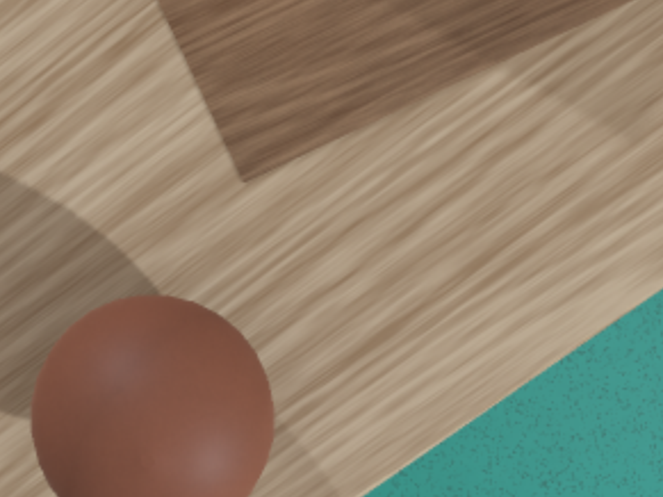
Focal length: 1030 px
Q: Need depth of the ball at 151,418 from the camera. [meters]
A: 0.211
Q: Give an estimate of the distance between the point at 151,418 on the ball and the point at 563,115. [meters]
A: 0.13
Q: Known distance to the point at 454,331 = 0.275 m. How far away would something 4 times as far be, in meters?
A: 1.1
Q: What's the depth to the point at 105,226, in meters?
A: 0.258
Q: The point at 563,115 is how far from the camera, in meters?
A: 0.269
